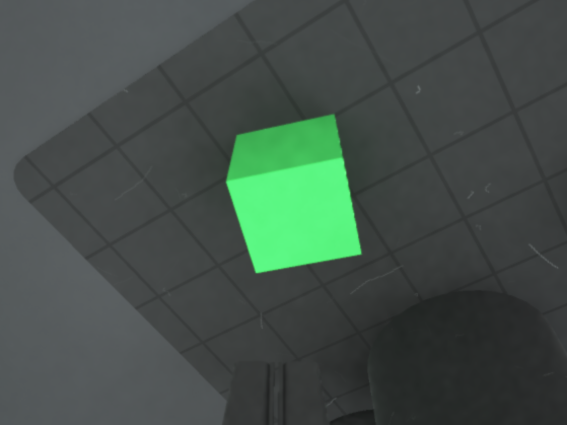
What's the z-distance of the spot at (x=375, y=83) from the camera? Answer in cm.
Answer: 15.7 cm
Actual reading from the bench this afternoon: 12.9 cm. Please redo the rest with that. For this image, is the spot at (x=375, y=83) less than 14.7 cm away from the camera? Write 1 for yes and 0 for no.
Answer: 1
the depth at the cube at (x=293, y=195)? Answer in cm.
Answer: 11.6 cm
